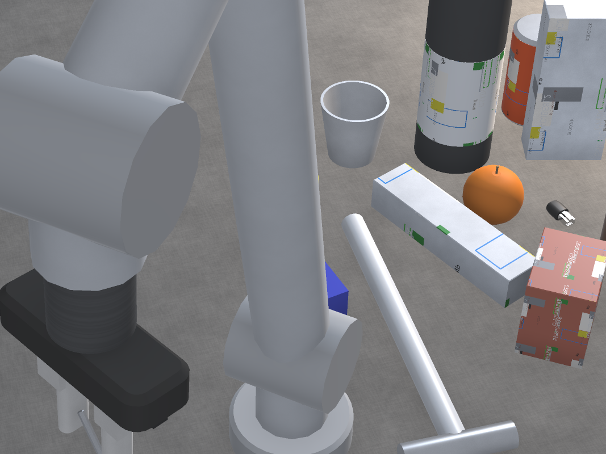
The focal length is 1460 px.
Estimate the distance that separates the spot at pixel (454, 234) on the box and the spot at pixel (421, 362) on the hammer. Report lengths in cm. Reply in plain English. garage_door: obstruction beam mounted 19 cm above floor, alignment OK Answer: The spot at pixel (454, 234) on the box and the spot at pixel (421, 362) on the hammer are 18 cm apart.
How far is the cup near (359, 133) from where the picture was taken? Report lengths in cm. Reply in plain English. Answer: The camera sees the cup near (359, 133) at a depth of 163 cm.
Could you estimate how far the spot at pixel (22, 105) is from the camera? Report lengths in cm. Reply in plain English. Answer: The depth of the spot at pixel (22, 105) is 77 cm.
